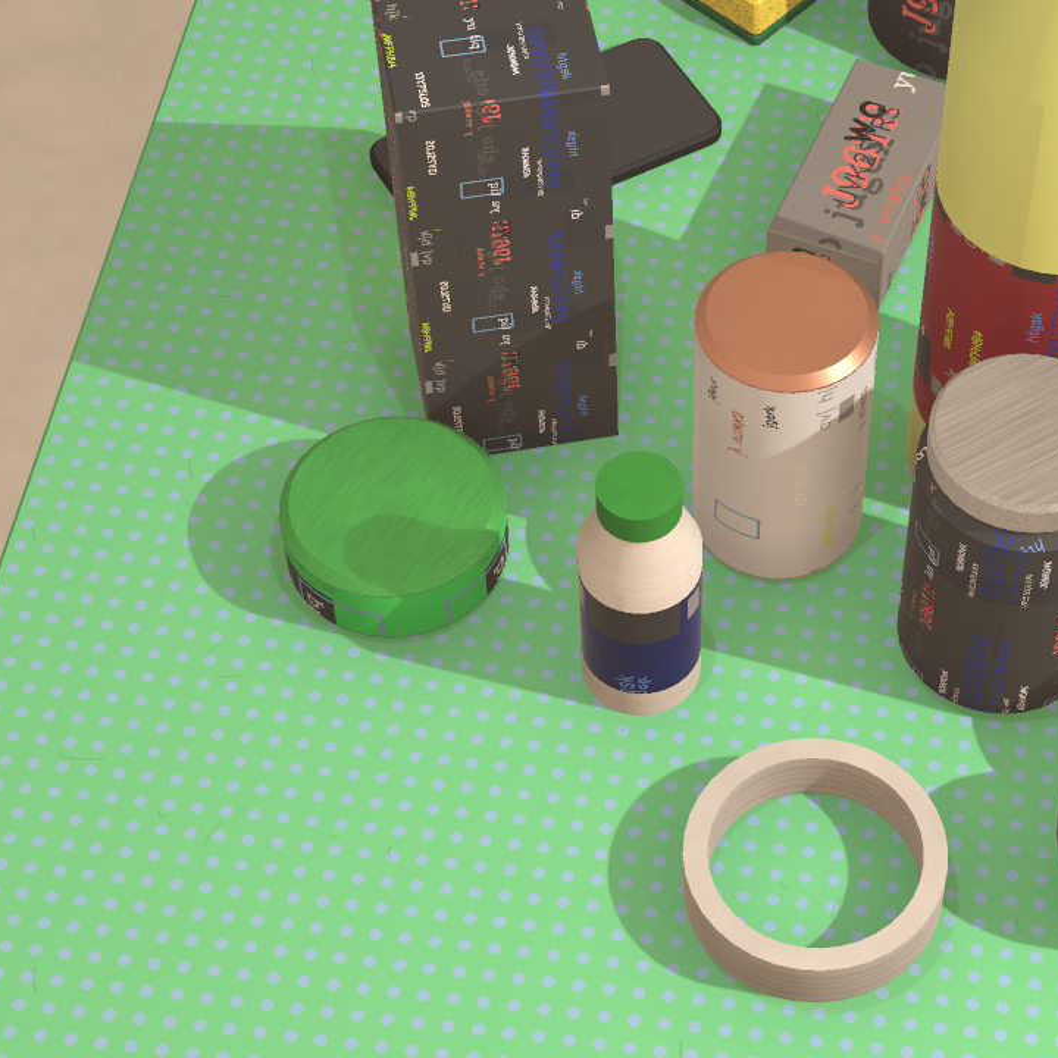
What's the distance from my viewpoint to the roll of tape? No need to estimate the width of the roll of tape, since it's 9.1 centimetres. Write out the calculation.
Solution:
True size = 9.1 cm, as given
Edges: (684, 866), (946, 874)
Size in the image = √((946 - 684)² + (874 - 866)²) = 262 px
Focal length ≈ 2740 px
Distance from the camera = focal length · true size / size in the image = 2740 · 9.1 / 262 = 95.2 cm
